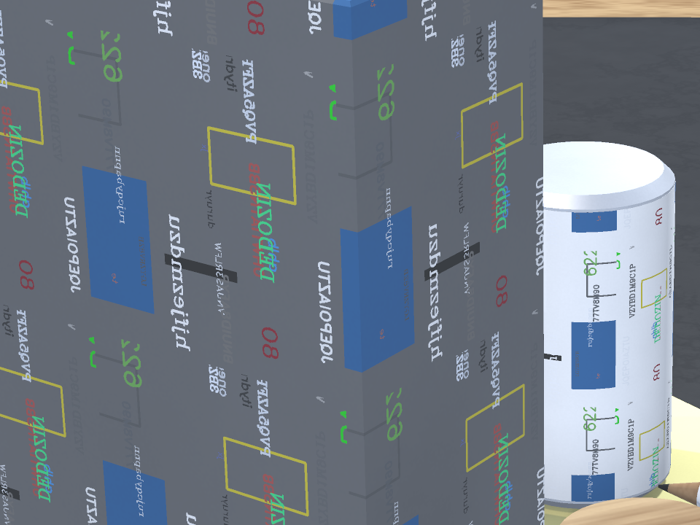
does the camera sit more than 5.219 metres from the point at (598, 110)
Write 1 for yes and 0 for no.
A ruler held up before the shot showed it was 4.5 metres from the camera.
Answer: 0
